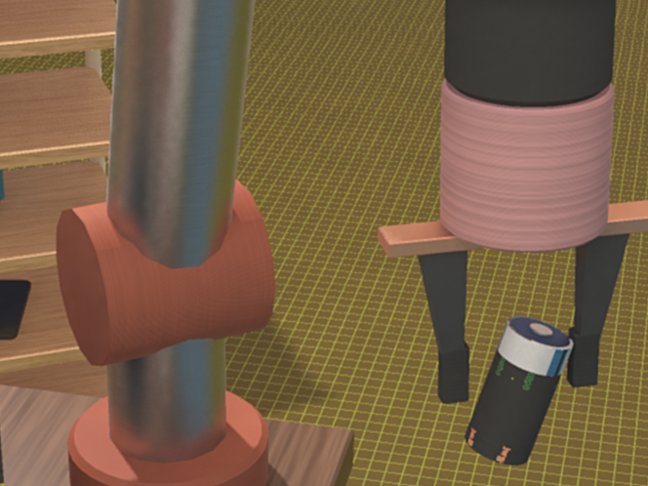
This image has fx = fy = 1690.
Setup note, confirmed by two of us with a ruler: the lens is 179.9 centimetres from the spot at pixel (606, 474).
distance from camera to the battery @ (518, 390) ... 49.7 centimetres
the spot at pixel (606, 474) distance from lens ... 179.9 centimetres
